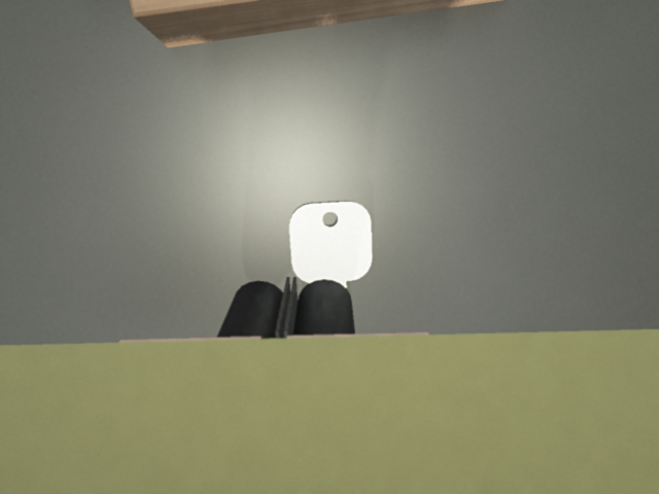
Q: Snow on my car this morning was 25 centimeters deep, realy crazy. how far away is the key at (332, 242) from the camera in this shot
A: Around 10.2 centimeters
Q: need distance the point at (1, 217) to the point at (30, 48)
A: Around 3.9 centimeters
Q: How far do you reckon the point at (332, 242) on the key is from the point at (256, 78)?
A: Around 4.2 centimeters
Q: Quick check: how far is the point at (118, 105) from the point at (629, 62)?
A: Around 12.4 centimeters
